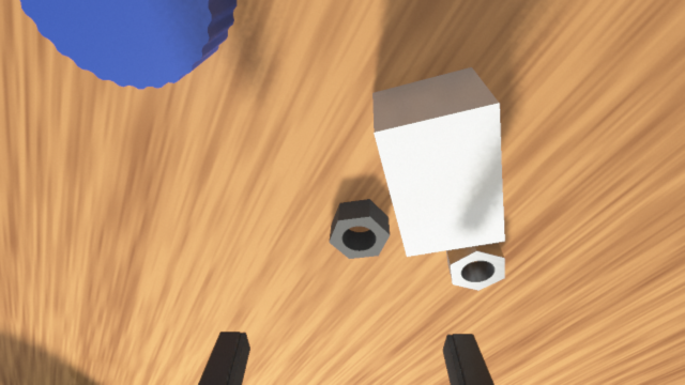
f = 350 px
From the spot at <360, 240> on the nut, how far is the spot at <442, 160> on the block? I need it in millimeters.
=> 75 mm
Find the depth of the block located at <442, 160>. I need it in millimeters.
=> 117 mm
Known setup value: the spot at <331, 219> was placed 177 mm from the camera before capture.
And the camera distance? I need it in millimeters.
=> 177 mm
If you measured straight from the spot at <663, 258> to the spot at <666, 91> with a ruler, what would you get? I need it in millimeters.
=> 97 mm
